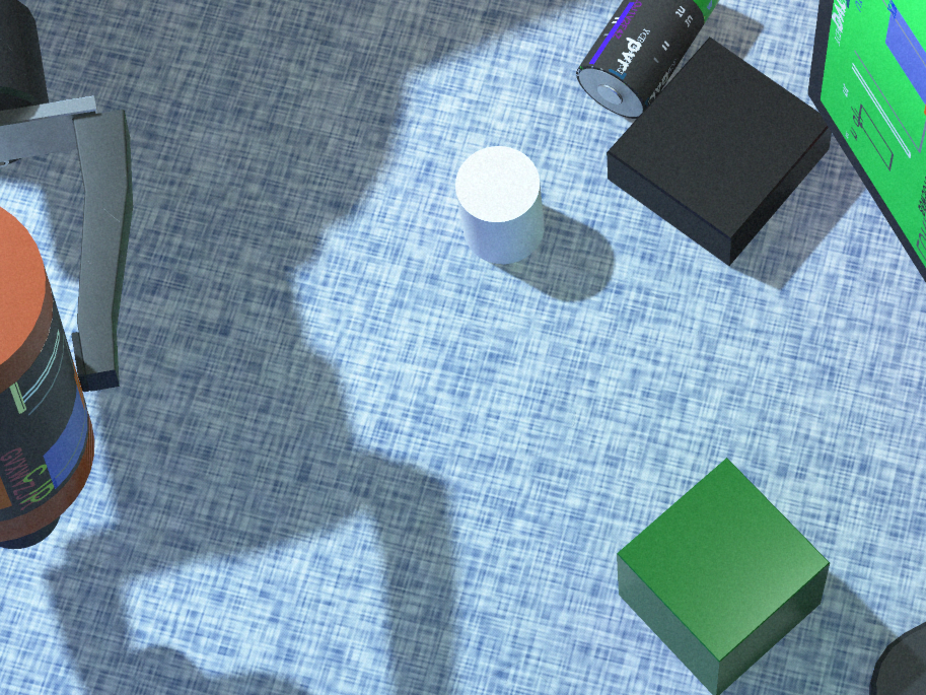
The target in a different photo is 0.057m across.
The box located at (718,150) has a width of 0.065m.
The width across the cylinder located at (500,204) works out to 0.031m.
